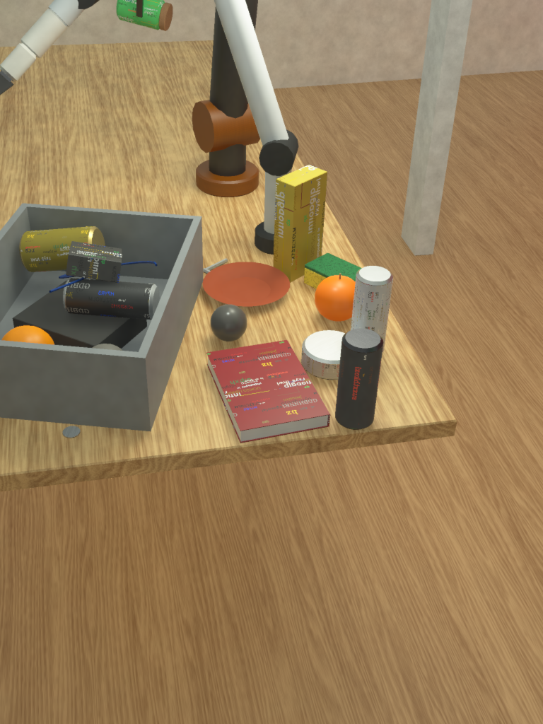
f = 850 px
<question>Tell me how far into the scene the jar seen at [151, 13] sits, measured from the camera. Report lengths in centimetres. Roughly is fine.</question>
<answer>187 centimeters</answer>
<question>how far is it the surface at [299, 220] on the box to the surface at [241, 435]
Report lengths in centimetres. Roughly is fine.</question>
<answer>44 centimeters</answer>
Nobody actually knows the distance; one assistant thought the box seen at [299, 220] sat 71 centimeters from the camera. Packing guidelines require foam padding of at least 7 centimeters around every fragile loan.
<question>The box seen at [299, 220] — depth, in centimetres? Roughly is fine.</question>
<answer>140 centimeters</answer>
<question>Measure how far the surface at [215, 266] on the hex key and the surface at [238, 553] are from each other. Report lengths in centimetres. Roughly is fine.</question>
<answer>65 centimeters</answer>
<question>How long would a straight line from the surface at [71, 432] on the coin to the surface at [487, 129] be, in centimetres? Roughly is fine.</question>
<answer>323 centimeters</answer>
